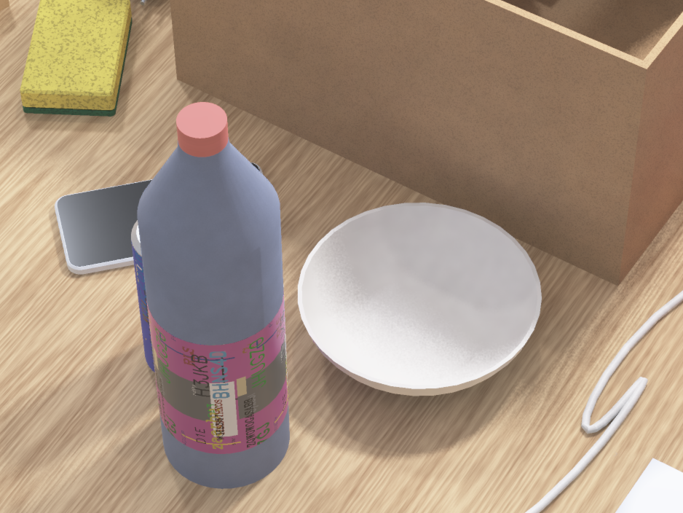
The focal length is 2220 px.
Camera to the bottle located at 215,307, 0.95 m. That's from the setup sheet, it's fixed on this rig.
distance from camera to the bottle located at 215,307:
0.95 m
